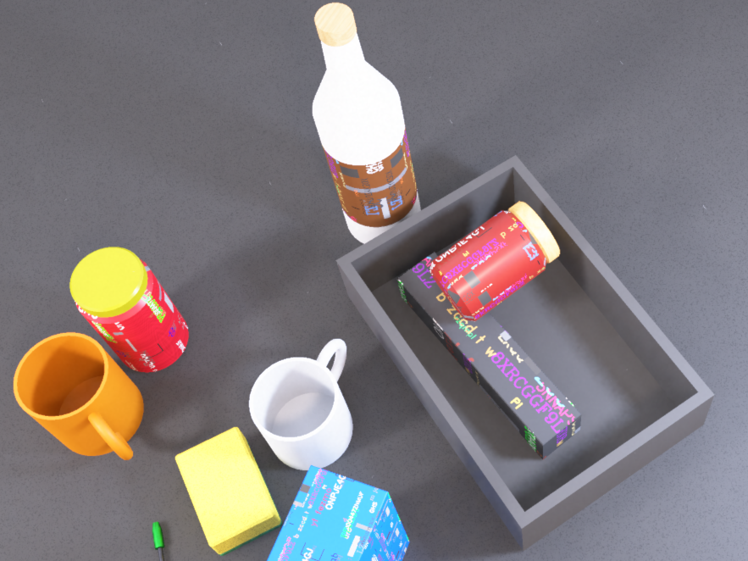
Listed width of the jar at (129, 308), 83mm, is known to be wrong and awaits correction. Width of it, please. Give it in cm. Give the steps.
Distance from the camera ≈ 95.9 cm
Endpoints: (98, 332), (161, 285)
Apparent size = sqrt((161 - 98)^2 + (332 - 285)^2) = 79 px
Focal length ≈ 1110 px
True size = distance from the camera * apparent size / focal length = 95.9 * 79 / 1110 = 6.8 cm
